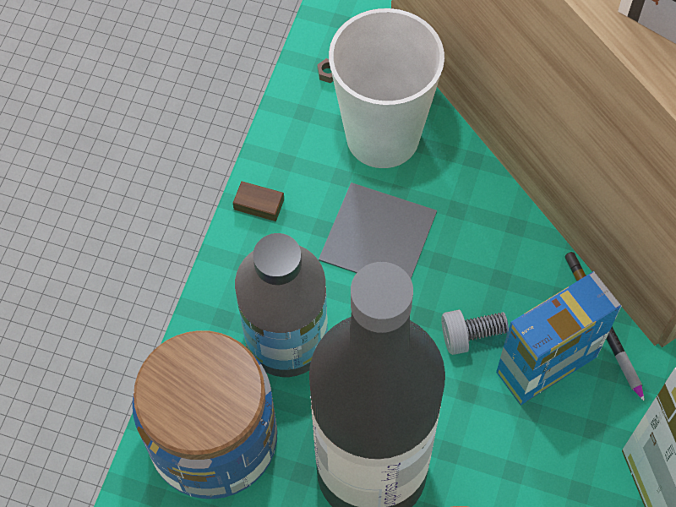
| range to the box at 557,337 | 83 cm |
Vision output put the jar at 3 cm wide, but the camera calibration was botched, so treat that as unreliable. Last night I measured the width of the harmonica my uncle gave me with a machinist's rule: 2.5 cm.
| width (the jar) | 9 cm |
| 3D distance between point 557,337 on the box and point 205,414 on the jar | 23 cm |
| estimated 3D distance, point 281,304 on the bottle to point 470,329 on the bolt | 16 cm |
